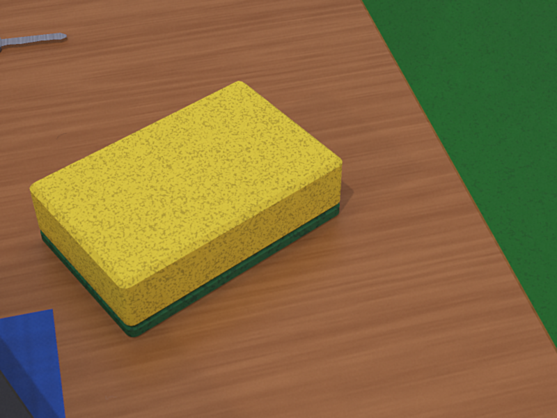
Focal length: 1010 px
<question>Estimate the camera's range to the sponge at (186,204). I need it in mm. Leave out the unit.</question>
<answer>383</answer>
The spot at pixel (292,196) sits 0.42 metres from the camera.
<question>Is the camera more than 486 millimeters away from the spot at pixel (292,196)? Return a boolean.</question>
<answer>False</answer>
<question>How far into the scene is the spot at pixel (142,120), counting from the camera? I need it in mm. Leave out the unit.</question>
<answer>499</answer>
